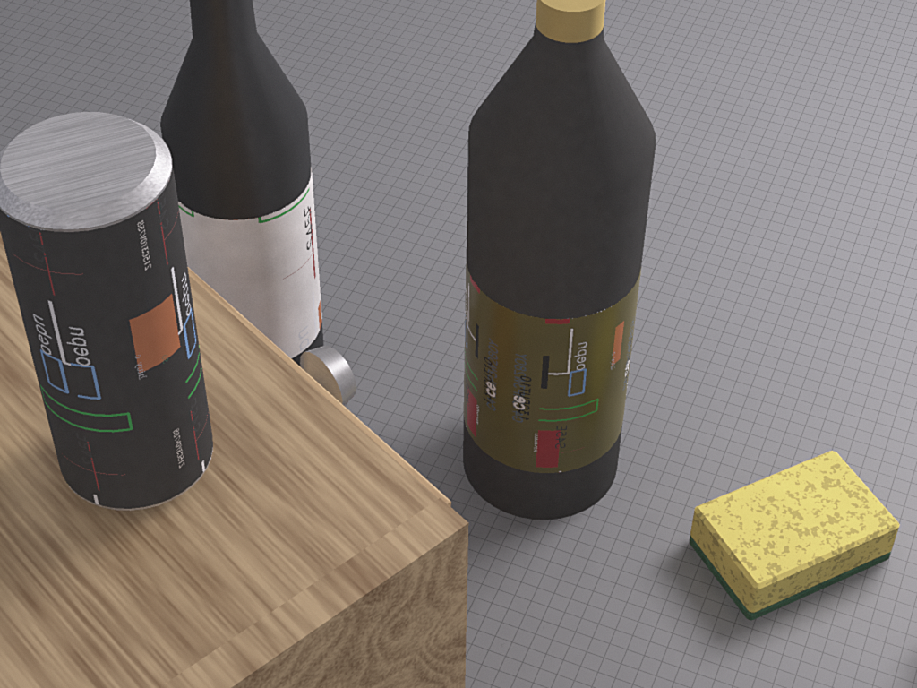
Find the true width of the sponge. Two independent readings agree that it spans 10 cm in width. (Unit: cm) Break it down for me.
True size ≈ 10.0 cm, as given
Answer: 10.0 cm
